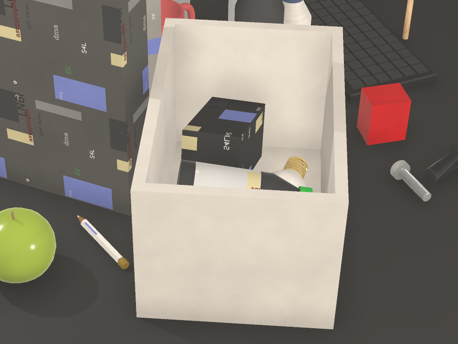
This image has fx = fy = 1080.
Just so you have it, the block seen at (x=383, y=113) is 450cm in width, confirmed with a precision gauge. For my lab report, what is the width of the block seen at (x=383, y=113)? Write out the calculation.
450cm can't be right, so I'll go by the picture.
Depth ~ 132.2 cm
Endpoints: (358, 117), (409, 110)
Size in the image = sqrt((409 - 358)**2 + (117 - 110)**2) = 51 px
Real size = depth * size in the image / focal length = 132.2 * 51 / 1080 = 6.2 cm
